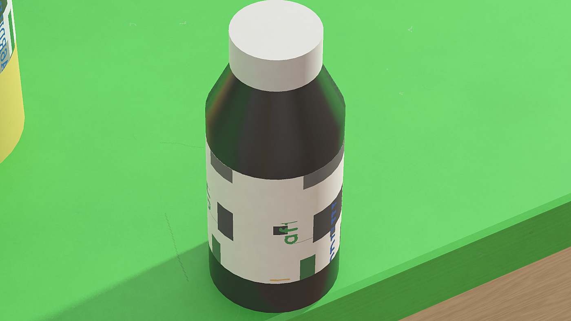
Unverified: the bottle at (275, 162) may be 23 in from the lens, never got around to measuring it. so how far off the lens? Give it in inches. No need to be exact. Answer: 24
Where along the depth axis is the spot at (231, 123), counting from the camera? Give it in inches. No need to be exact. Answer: 24
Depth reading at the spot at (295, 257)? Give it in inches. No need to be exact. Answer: 25
